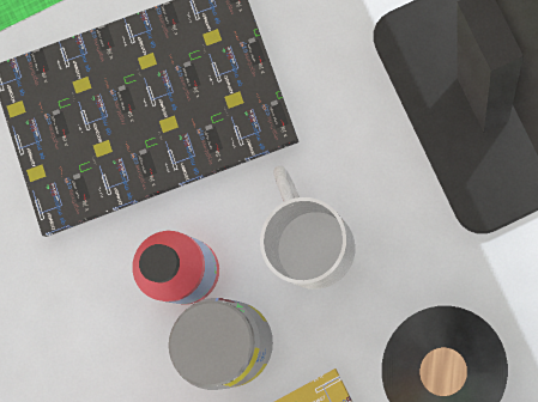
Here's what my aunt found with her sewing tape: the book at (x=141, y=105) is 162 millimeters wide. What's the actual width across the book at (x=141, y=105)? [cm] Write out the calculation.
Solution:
Actual size ≈ 16.2 cm (from the question)
So the width is 16.2 cm.
